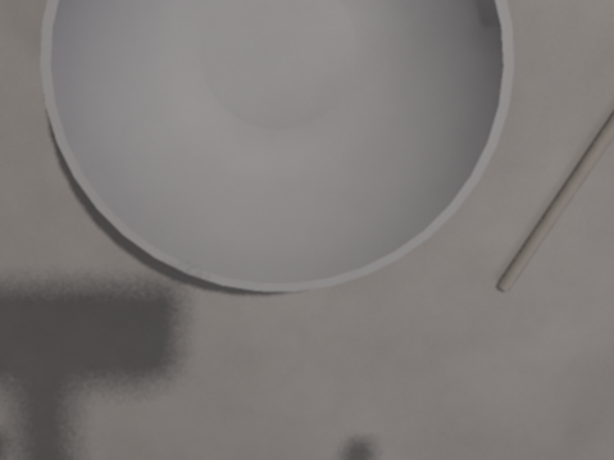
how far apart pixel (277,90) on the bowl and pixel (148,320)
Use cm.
about 10.9 cm
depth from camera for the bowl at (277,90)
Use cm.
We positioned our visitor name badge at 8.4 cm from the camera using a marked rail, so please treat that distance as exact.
about 26.7 cm
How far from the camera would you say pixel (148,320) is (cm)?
about 30.9 cm
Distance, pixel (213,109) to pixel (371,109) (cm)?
about 5.5 cm
